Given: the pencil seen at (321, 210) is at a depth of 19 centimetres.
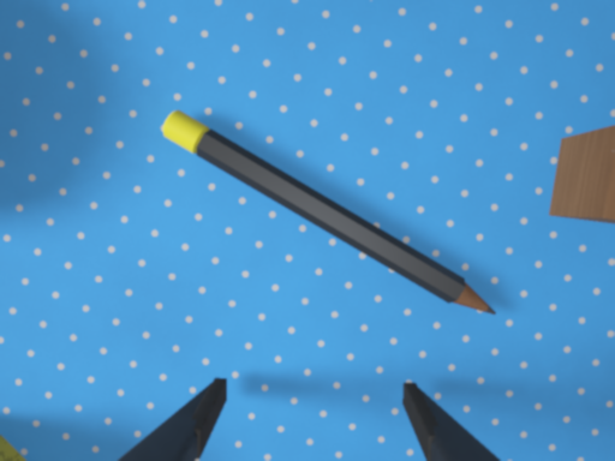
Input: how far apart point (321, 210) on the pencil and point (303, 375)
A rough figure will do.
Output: around 8 centimetres
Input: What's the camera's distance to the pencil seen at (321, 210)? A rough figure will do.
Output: 19 centimetres
